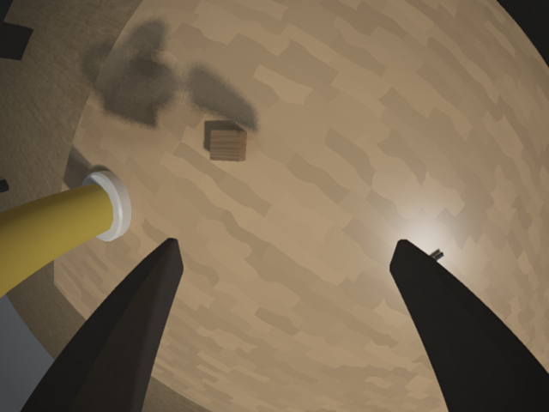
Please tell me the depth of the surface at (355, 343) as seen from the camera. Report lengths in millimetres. 252mm
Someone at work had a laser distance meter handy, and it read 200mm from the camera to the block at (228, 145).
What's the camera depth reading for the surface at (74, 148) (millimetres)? 253mm
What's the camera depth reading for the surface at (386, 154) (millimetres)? 203mm
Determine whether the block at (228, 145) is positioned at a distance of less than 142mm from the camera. Nope
